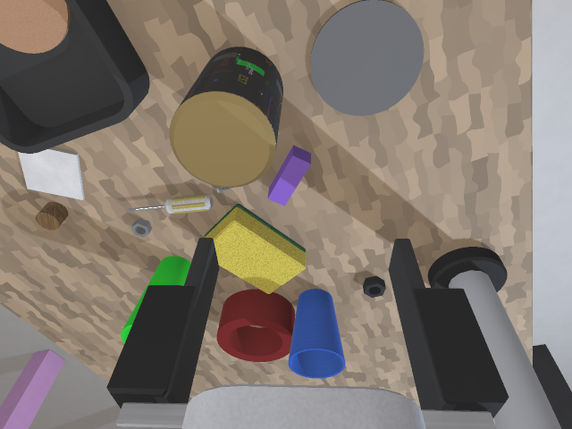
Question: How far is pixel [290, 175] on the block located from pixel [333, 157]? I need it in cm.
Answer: 5 centimetres

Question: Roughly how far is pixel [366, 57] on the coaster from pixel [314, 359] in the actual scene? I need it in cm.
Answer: 36.9 centimetres

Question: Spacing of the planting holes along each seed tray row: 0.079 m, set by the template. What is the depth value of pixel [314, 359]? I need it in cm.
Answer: 49 centimetres

